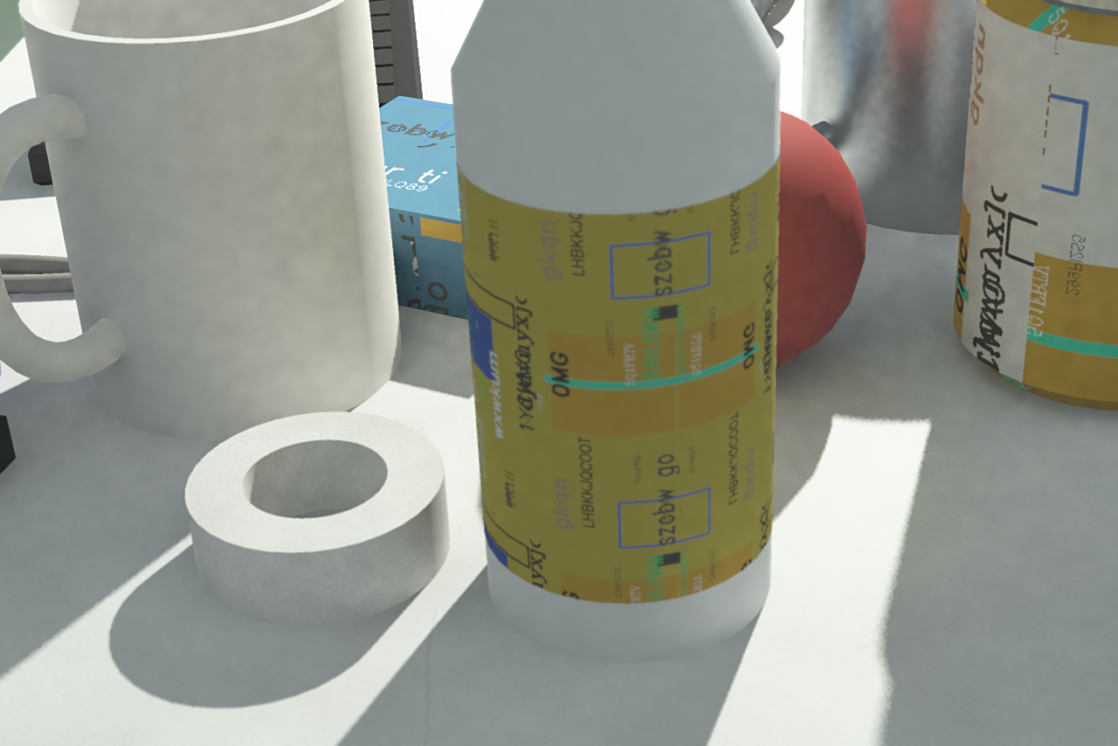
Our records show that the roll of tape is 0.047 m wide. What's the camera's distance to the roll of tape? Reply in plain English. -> 0.318 m.
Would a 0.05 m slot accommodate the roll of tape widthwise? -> yes
